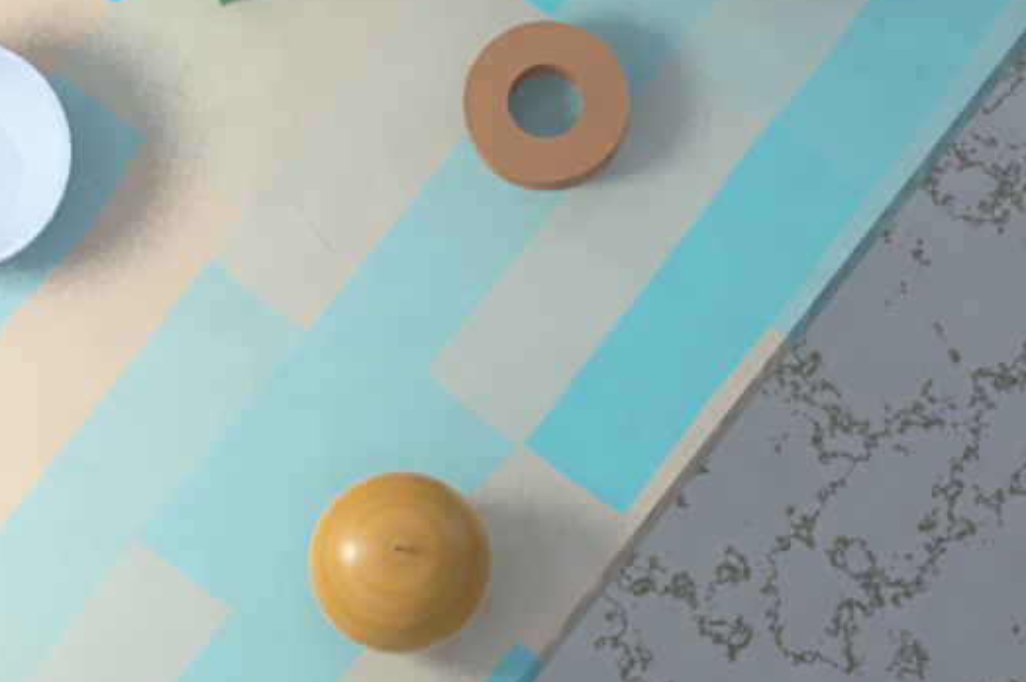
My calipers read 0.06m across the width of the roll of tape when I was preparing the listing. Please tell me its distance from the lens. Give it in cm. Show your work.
Physical size ~ 6.0 cm (given)
Edge pixels: (463, 106), (628, 106)
Size in pixels = 628 - 463 = 165 px
Focal length ~ 7090 px
Depth = focal length * physical size / size in pixels = 7090 * 6.0 / 165 = 257.8 cm
